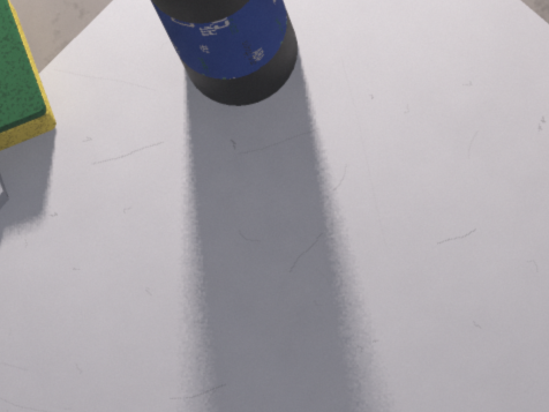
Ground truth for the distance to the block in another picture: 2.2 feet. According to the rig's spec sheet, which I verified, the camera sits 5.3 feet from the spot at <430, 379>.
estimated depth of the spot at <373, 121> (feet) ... 5.5
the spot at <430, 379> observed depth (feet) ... 5.3
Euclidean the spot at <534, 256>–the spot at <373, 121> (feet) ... 0.5
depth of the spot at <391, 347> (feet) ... 5.3
